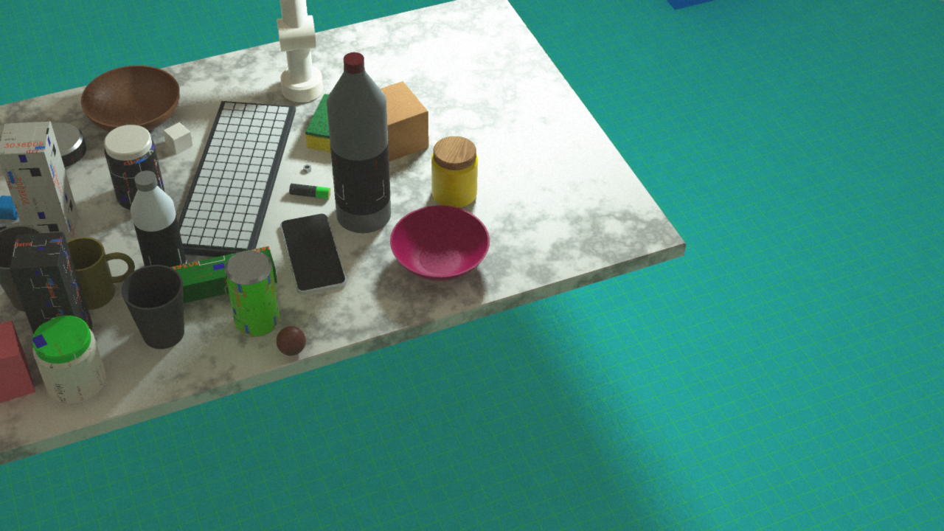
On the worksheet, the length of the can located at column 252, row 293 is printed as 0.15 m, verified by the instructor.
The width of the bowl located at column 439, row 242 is 0.17 m.
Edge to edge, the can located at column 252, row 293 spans 0.07 m.
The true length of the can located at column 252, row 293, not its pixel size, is 0.15 m.
